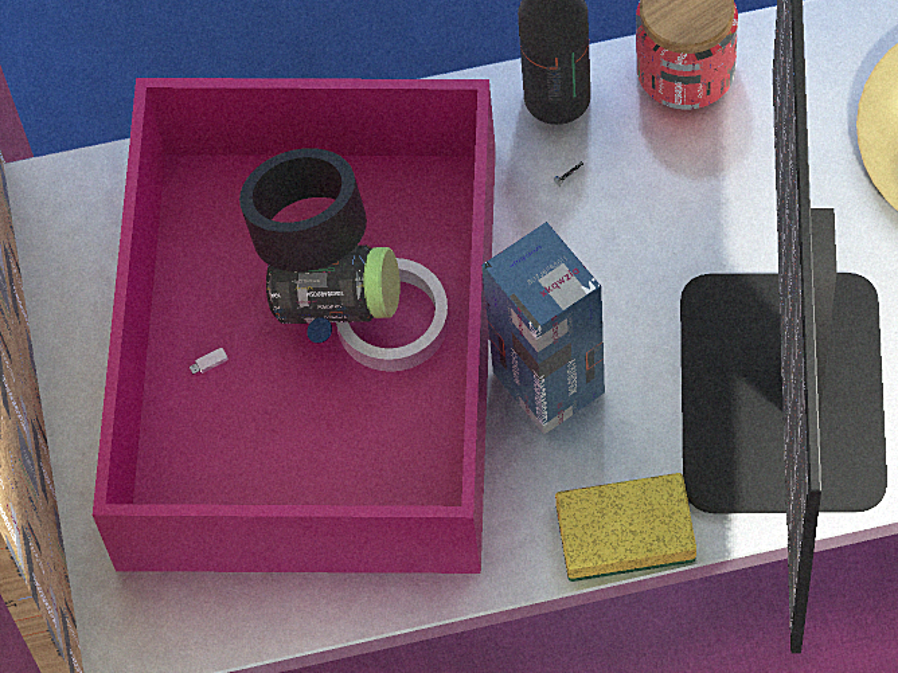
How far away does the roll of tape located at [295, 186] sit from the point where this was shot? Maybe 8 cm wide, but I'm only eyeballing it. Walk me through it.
Actual span ~ 9.5 cm
Edge pixels: (249, 228), (358, 191)
Span in the image = sqrt((358 - 249)**2 + (228 - 191)**2) = 115 px
Focal length ~ 3060 px
Depth = focal length * actual span / span in the image = 3060 * 9.5 / 115 = 252.8 cm
